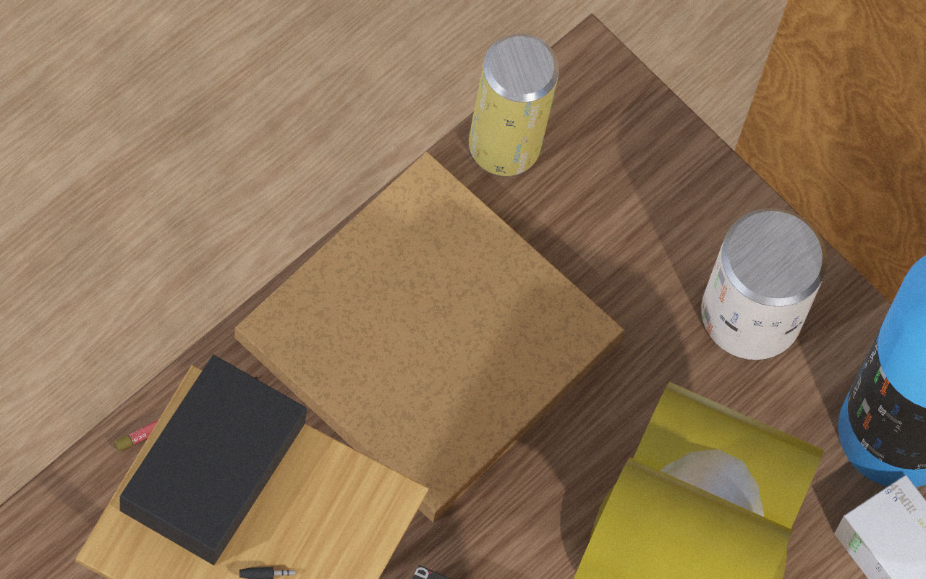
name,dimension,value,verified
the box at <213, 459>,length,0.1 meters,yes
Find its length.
0.1 meters

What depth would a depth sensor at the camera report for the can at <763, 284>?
2.3 meters

